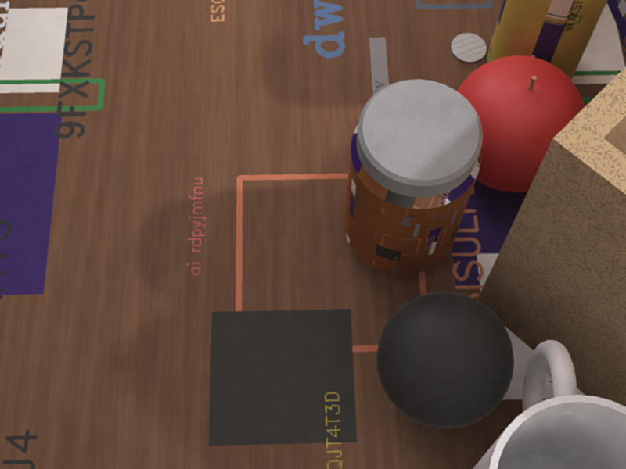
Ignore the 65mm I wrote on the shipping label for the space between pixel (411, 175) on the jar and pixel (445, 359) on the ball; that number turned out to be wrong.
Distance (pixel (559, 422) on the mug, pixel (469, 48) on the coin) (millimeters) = 259
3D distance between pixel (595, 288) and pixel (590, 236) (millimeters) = 35
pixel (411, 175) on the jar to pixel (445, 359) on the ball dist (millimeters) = 86
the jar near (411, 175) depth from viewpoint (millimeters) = 420
